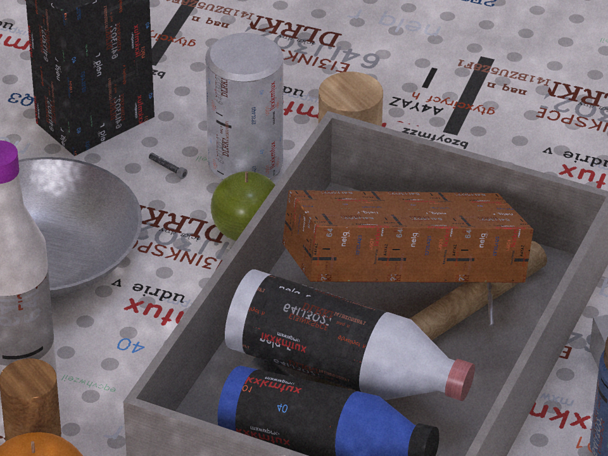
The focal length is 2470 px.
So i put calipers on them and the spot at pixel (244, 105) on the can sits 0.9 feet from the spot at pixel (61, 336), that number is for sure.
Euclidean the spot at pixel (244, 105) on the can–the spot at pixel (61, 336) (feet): 0.9
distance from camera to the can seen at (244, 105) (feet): 7.4
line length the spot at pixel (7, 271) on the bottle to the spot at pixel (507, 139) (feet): 1.9
